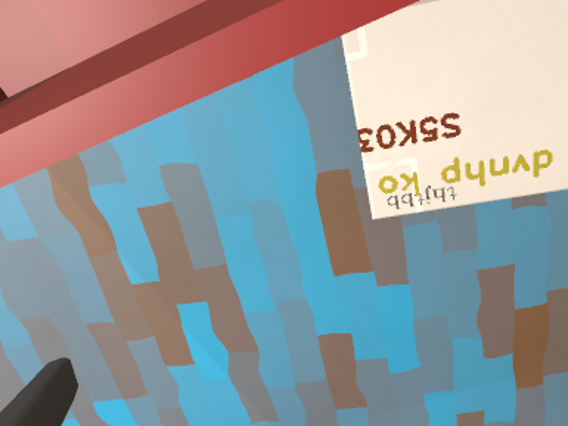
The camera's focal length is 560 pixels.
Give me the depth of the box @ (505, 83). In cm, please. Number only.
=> 11.8
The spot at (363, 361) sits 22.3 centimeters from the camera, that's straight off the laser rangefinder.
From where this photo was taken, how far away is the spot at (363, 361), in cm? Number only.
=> 22.3
